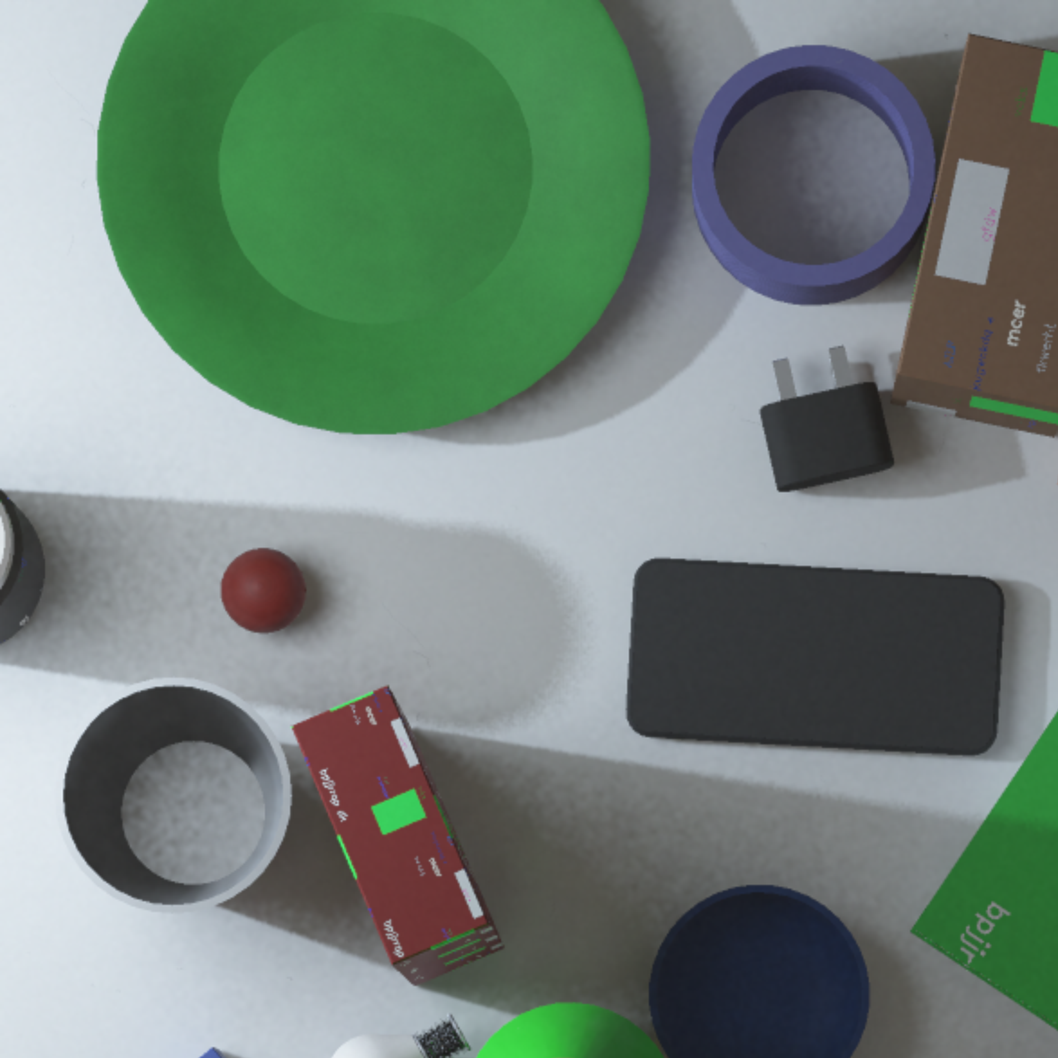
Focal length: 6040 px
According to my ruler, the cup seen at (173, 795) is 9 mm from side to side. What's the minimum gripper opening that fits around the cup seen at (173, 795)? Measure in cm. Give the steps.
9 mm can't be right, so I'll go by the picture.
Depth ≈ 222.5 cm
Edge pixels: (90, 878), (256, 712)
Size in the image = sqrt((256 - 90)^2 + (878 - 712)^2) = 235 px
Real size = depth * size in the image / focal length = 222.5 * 235 / 6040 = 8.7 cm
